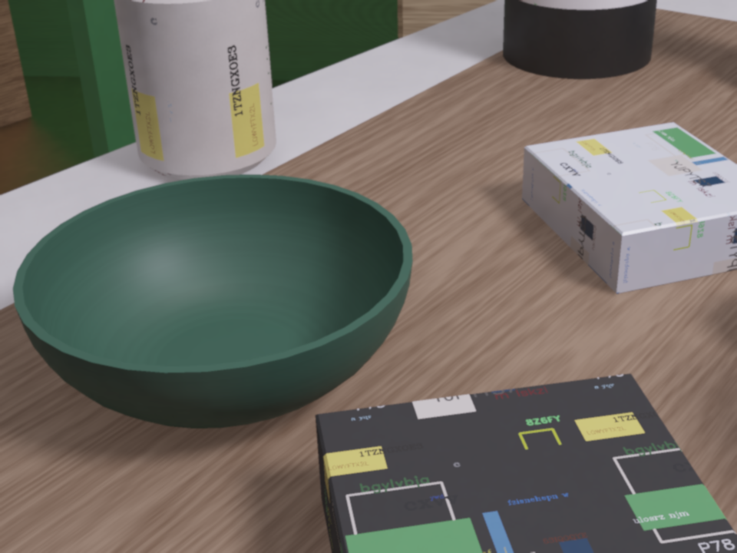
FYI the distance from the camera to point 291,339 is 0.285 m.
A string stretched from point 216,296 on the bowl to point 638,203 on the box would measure 0.125 m.
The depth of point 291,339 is 0.285 m.
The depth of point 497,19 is 0.534 m.
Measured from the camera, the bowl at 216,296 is 0.301 m away.
